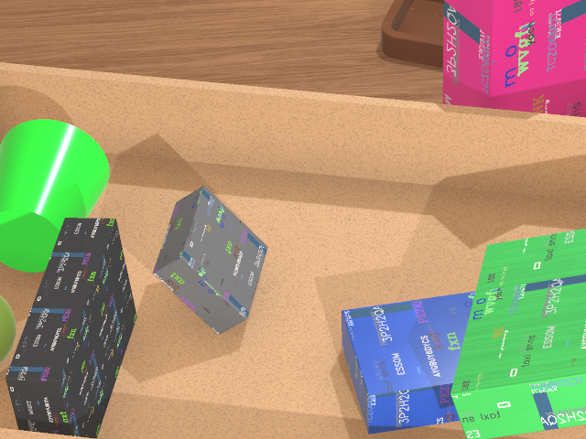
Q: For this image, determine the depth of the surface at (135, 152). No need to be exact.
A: 2.4 metres
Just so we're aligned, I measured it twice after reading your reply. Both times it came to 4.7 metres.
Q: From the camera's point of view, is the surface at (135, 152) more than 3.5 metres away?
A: yes
